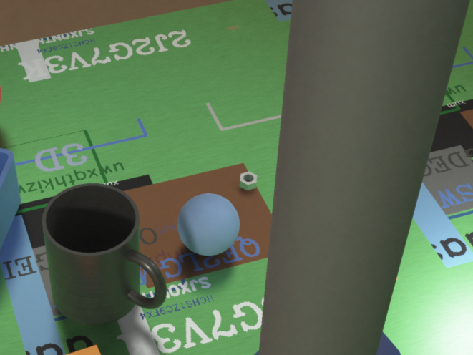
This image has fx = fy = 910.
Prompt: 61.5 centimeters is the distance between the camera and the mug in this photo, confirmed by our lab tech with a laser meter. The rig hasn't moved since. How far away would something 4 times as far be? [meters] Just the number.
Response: 2.46

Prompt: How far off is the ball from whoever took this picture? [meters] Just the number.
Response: 0.667

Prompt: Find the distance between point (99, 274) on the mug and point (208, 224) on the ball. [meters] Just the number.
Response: 0.1

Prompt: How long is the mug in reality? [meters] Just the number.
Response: 0.102

